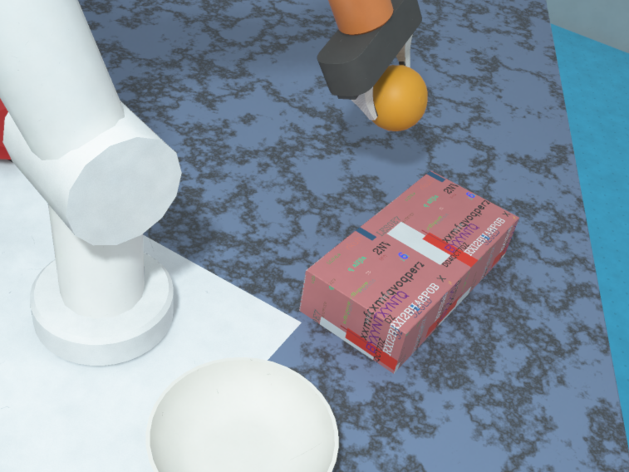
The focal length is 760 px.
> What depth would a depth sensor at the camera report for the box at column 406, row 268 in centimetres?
70.5
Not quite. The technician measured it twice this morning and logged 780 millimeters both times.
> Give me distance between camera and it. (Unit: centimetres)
78
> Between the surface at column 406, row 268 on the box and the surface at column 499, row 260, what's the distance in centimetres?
17.6
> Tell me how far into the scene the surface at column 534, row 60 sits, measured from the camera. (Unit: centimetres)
131.1
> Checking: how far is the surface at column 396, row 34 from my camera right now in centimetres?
80.7
